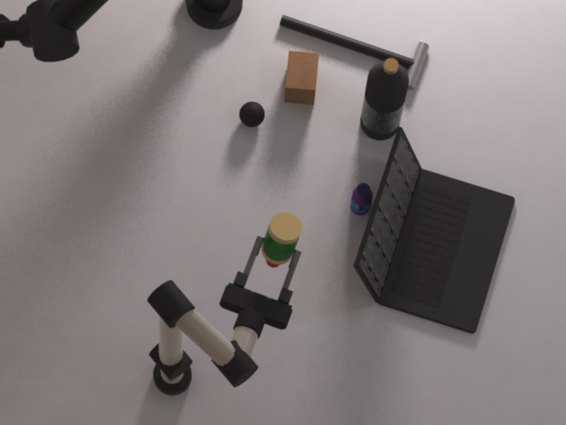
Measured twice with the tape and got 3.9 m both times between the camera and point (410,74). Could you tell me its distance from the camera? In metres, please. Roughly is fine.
3.9

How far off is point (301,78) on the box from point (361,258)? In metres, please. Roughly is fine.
0.4

